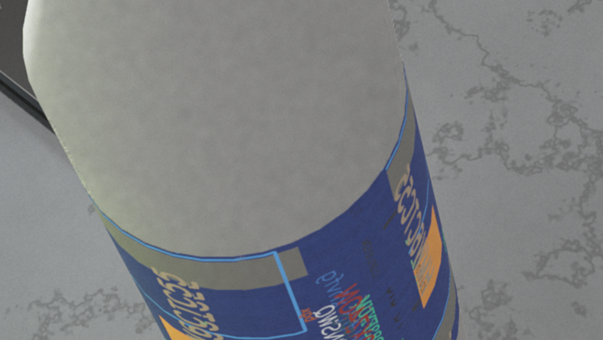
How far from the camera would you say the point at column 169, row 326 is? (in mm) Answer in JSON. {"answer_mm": 473}
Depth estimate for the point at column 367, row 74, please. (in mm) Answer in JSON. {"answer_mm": 398}
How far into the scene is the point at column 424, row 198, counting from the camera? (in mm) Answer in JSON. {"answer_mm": 462}
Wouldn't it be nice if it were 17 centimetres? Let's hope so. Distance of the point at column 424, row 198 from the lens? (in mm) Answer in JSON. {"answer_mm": 462}
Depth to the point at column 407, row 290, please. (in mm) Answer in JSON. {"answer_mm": 469}
